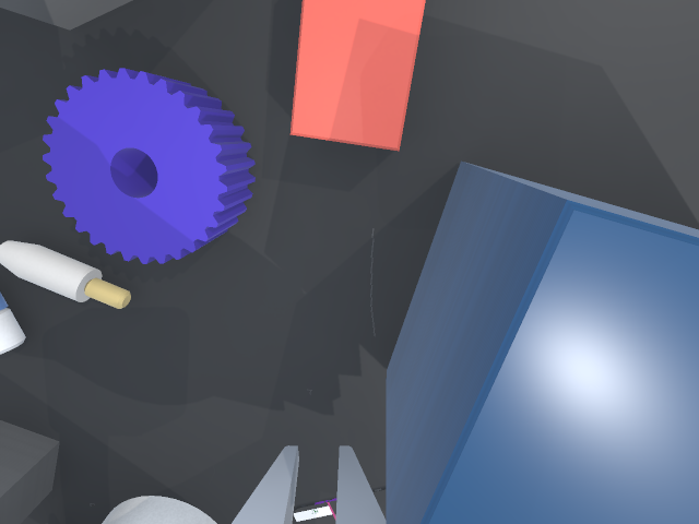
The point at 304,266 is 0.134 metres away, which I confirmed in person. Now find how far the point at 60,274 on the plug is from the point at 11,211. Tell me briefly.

It comes to 0.032 metres.

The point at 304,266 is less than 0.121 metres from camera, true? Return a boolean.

false

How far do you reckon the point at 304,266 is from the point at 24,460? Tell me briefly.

Straight line: 0.136 metres.

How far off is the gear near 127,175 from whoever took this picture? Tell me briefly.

0.112 metres from the camera.

